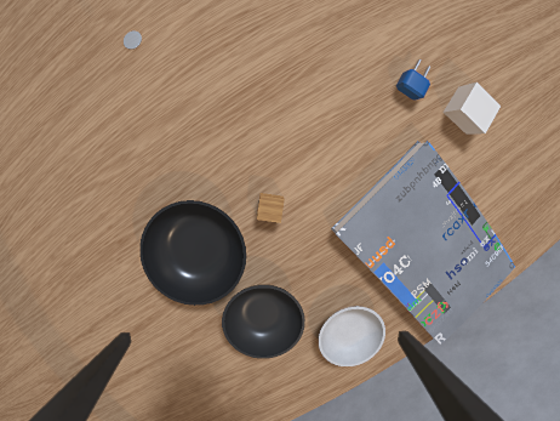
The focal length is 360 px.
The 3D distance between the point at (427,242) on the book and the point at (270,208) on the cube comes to 17.4 centimetres.
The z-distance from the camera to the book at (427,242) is 36.6 centimetres.
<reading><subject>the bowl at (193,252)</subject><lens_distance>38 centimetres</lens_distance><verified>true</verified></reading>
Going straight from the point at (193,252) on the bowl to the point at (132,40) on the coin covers 24.7 centimetres.
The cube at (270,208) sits 35.6 centimetres from the camera.
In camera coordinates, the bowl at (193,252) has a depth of 38 centimetres.
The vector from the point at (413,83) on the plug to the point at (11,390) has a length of 70.6 centimetres.
